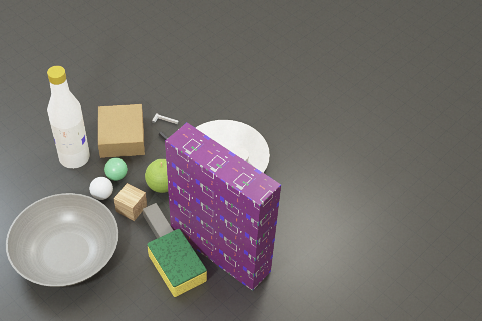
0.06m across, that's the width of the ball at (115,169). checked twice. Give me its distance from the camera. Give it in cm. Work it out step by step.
Actual span = 6.0 cm (from the question)
Opposite edges: (107, 177), (123, 161)
Span in the image = √((123 - 107)² + (177 - 161)²) = 23 px
Focal length ≈ 770 px
Depth = focal length × actual span / span in the image = 770 × 6.0 / 23 = 200.9 cm
